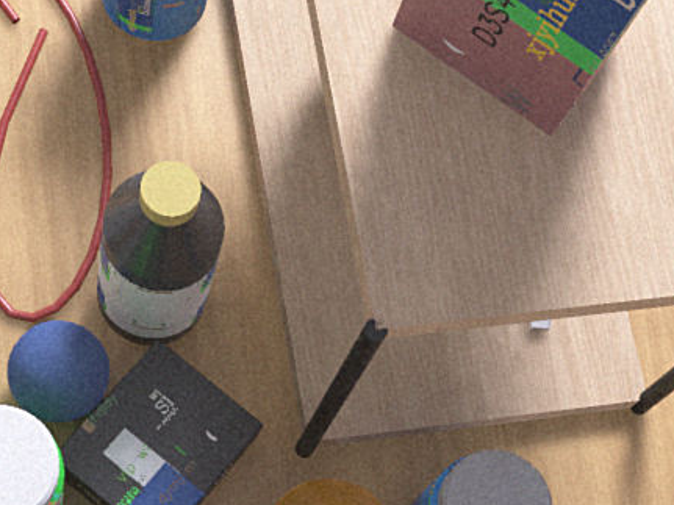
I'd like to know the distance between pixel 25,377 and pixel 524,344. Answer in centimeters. ~29.4 cm
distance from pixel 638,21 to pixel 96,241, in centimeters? ~33.9 cm
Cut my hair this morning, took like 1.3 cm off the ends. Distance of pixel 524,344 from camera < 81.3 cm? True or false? false
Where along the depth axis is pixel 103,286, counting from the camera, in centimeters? ~89.7 cm
